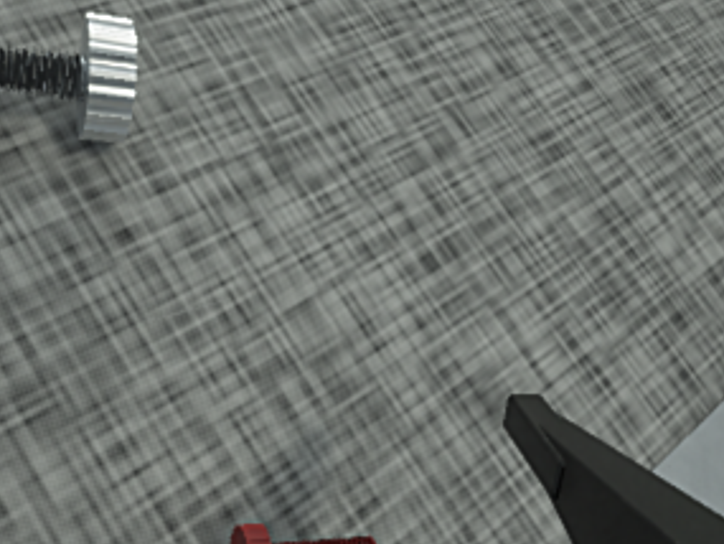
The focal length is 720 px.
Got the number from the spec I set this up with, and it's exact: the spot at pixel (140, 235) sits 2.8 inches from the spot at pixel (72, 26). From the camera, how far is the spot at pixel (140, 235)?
7.8 inches
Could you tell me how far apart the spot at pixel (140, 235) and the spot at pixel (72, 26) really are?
2.8 inches
